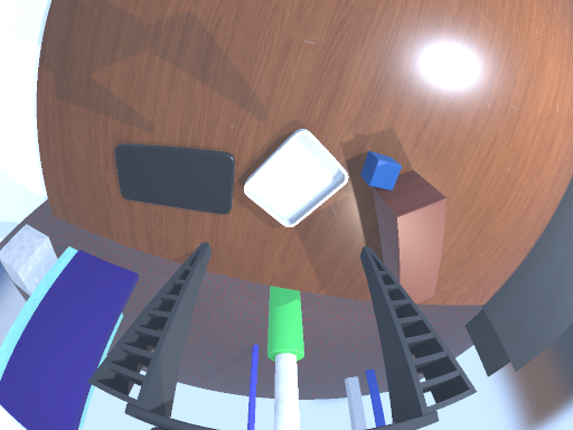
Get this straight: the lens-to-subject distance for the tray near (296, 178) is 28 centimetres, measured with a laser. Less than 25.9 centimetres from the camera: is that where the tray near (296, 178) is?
no
